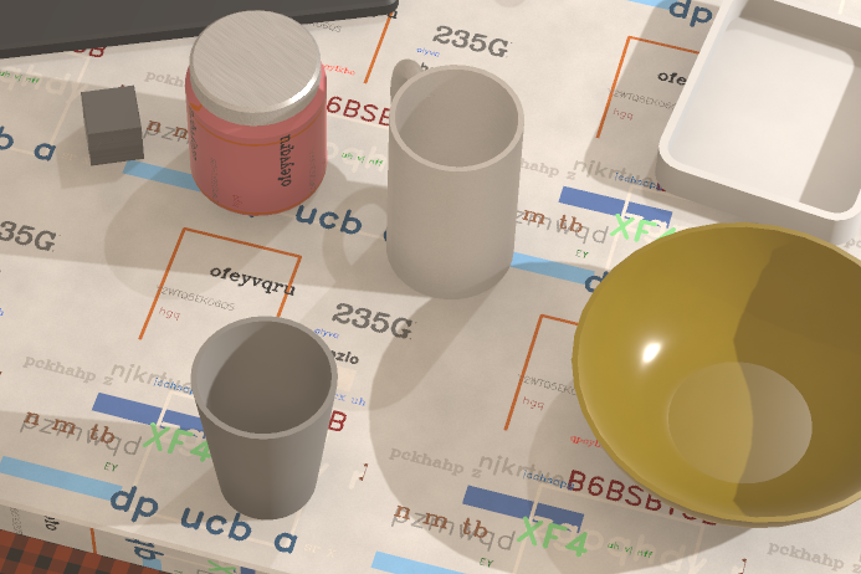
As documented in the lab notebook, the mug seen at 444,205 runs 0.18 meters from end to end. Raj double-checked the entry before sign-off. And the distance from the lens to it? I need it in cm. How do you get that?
Actual size = 18.0 cm (as stated)
Opposite edges: (448, 299), (459, 65)
Size in pixels = √((459 - 448)² + (299 - 65)²) = 234 px
Focal length ≈ 3090 px
Distance = focal length × actual size / size in pixels = 3090 × 18.0 / 234 = 237.7 cm
